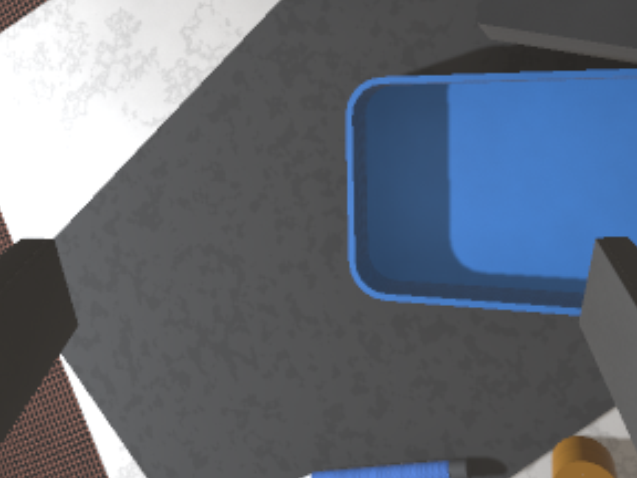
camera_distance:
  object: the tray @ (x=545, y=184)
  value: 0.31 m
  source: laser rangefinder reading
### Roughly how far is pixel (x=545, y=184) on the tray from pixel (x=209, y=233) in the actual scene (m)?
Straight line: 0.225 m.

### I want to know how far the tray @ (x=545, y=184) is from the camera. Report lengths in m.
0.31 m.

